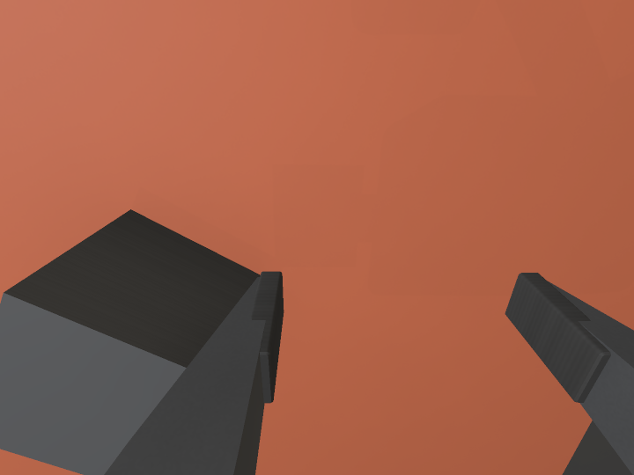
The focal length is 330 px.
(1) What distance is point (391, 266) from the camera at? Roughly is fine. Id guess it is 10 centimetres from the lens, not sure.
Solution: 14 centimetres
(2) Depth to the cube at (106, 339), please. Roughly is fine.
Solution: 8 centimetres
